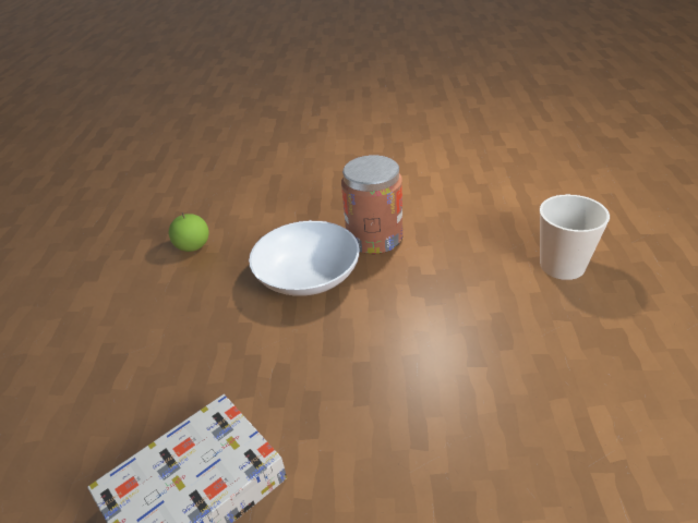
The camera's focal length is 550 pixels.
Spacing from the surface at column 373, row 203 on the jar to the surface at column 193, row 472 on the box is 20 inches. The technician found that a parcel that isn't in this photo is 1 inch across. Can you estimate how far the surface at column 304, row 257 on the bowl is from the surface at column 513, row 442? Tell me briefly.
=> It comes to 19.4 inches.
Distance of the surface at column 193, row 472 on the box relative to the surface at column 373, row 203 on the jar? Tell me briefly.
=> 20 inches
